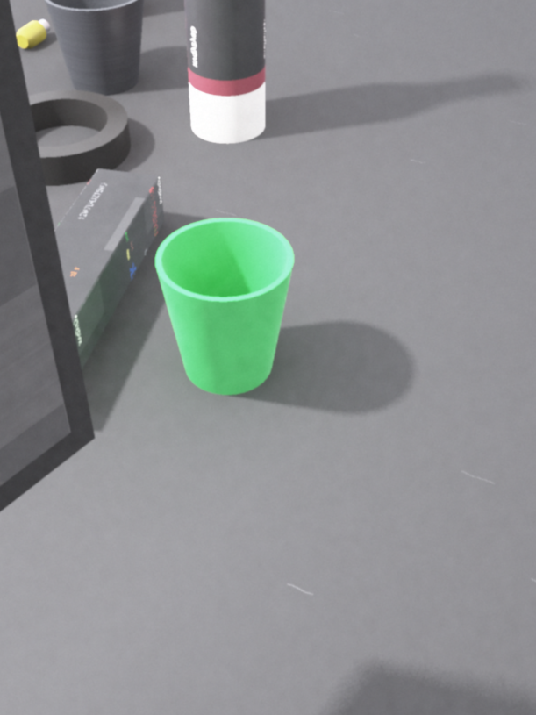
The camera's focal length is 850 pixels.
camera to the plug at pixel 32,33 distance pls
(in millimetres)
788 millimeters
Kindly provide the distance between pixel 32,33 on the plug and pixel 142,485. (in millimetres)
538 millimeters
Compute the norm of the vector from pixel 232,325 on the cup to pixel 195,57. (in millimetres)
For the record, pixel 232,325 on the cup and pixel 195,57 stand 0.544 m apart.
544 millimeters
